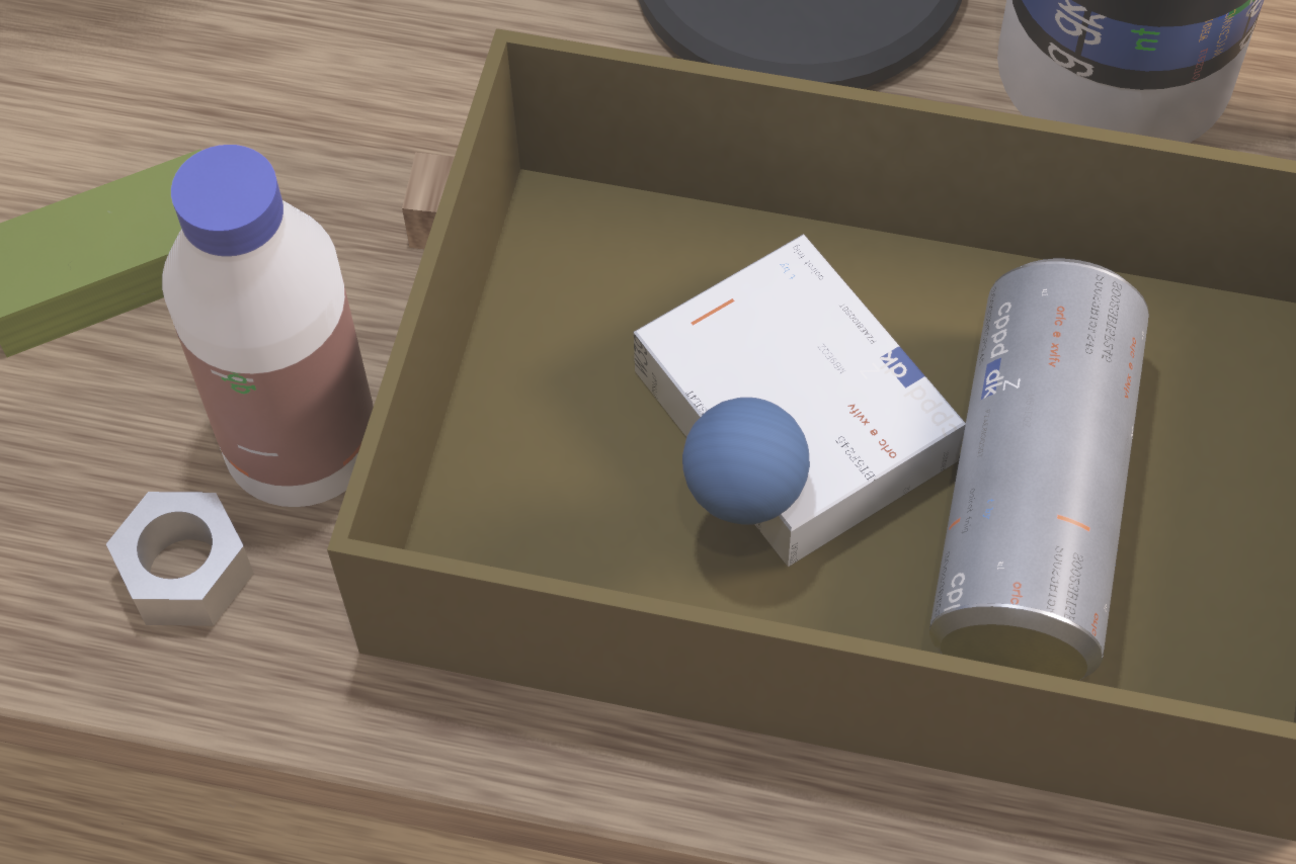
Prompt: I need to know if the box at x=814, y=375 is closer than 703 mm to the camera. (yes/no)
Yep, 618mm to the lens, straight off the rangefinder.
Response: Yes.

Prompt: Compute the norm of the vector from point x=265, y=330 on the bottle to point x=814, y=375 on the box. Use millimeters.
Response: Around 153 mm.

